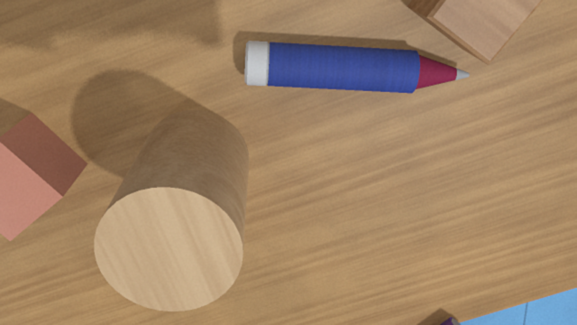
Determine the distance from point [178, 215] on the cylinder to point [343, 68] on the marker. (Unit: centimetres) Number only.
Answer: 9
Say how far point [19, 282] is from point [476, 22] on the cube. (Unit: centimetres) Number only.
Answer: 24.8
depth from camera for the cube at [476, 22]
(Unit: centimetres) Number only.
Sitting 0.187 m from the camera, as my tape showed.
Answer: 18.7
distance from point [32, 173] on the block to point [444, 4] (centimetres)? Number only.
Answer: 16.8
